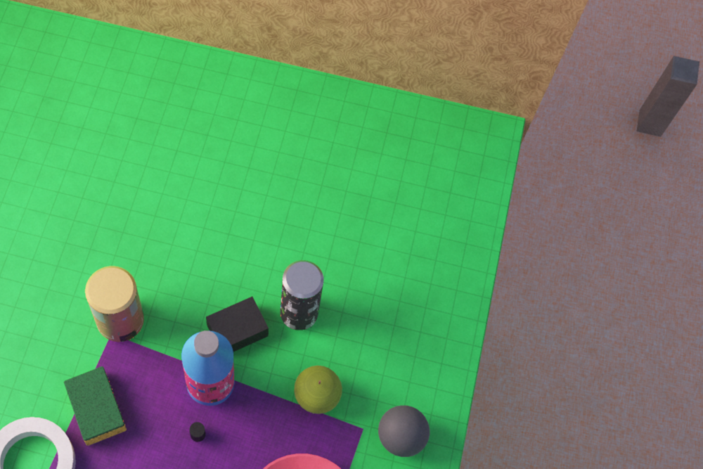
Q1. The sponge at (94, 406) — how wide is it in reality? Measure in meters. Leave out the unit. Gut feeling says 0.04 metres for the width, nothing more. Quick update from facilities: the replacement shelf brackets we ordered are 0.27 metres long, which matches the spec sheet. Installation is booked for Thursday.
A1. 0.06

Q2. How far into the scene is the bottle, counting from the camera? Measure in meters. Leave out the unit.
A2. 1.39

